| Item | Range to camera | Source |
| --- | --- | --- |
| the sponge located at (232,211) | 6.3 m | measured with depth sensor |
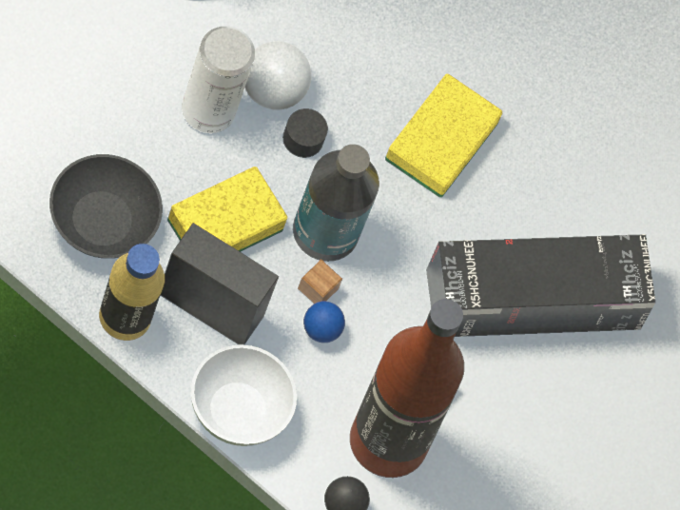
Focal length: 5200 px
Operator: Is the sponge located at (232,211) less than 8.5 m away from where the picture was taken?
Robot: Yes
